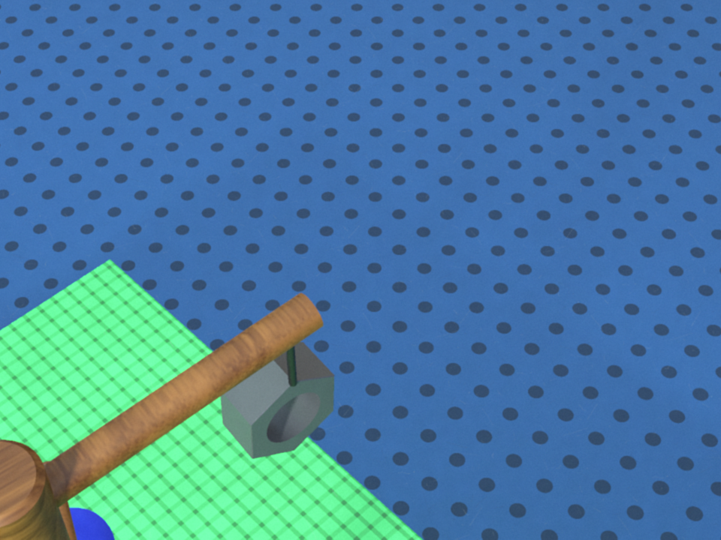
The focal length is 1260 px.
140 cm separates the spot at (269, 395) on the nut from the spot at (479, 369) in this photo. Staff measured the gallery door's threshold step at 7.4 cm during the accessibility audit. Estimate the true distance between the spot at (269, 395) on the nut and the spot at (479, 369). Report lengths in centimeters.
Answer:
The straight-line distance between the spot at (269, 395) on the nut and the spot at (479, 369) is 140 cm.
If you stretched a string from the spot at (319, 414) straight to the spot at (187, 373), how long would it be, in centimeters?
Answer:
The direct distance between the spot at (319, 414) and the spot at (187, 373) works out to 6.6 cm.
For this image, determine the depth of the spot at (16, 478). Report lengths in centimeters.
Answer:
The z-distance from the camera to the spot at (16, 478) is 30.6 cm.
